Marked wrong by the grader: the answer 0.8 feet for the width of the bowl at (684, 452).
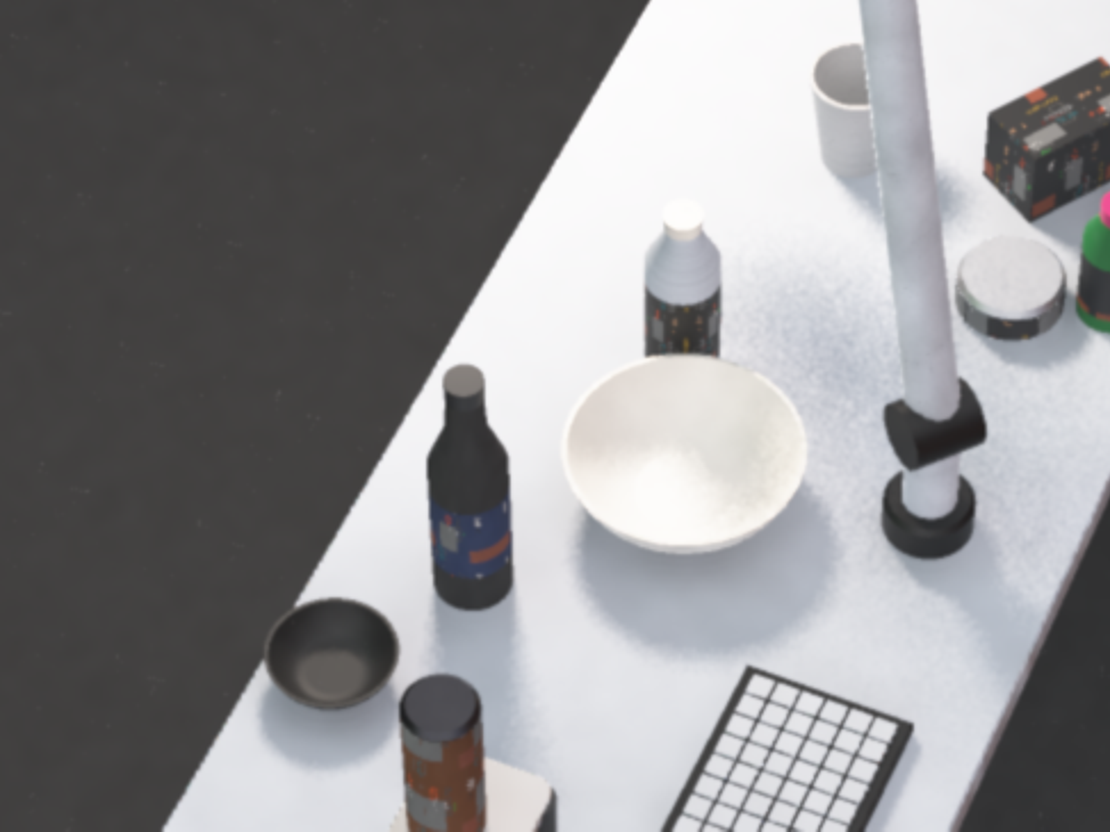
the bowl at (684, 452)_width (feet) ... 0.6
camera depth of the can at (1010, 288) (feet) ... 11.5
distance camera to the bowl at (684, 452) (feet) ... 11.3
